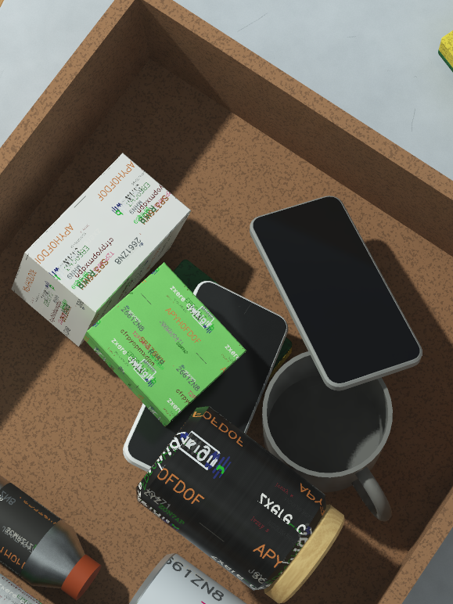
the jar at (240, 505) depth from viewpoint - 0.999 metres
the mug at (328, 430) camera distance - 1.16 metres
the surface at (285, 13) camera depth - 1.244 metres
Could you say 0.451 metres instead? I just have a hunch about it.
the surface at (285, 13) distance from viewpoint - 1.244 metres
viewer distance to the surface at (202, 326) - 1.08 metres
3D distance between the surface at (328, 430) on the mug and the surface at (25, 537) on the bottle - 0.233 metres
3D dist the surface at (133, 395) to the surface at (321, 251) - 0.18 metres
